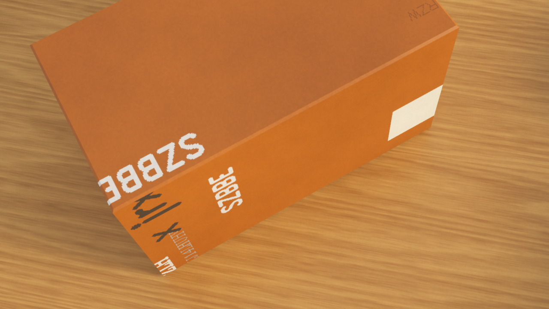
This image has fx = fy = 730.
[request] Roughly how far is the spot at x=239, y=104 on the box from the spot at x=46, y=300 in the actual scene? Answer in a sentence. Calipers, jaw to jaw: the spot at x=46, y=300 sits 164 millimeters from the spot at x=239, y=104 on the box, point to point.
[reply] I get 164 millimeters.
